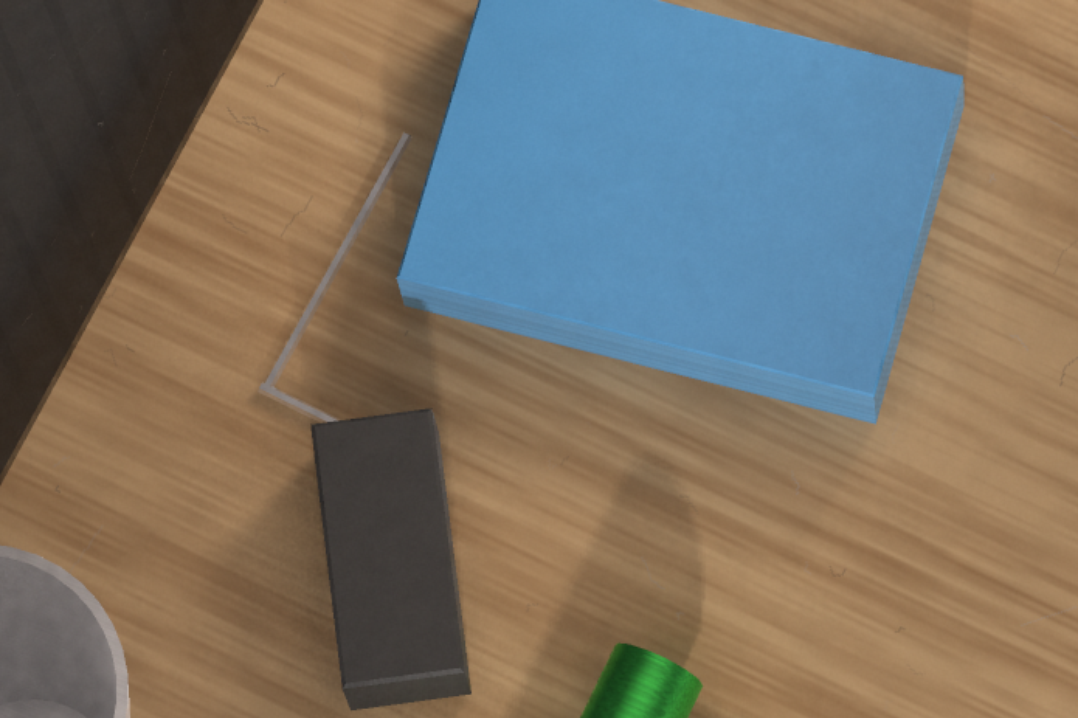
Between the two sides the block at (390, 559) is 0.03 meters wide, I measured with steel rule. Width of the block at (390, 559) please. 0.03 meters
